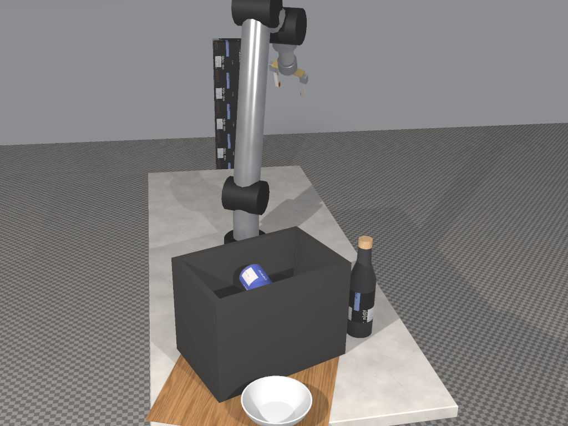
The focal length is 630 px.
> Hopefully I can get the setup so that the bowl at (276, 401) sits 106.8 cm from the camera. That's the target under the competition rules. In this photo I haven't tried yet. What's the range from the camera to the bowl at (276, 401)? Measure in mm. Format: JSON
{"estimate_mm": 1195}
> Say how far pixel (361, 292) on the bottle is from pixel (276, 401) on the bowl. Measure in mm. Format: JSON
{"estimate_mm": 304}
